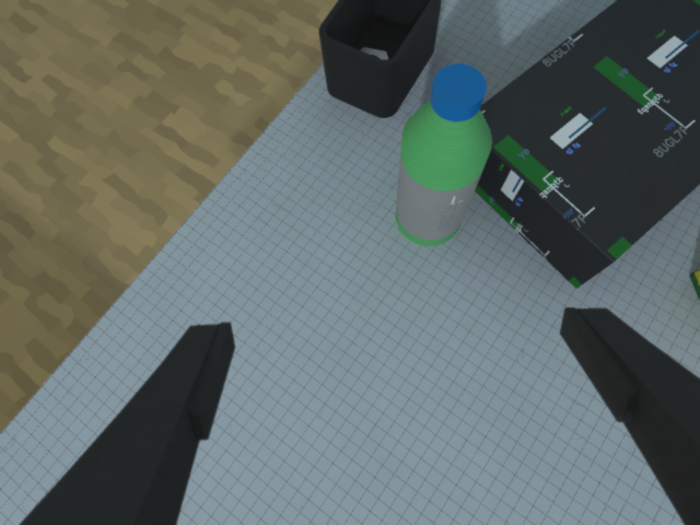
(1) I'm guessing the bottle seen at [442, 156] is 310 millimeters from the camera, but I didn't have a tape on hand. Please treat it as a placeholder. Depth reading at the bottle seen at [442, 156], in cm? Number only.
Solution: 30.8
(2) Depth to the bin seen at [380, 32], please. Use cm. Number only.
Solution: 51
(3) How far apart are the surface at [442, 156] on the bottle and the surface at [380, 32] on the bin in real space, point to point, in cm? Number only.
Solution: 26.7
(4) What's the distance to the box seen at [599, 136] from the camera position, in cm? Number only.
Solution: 38.2
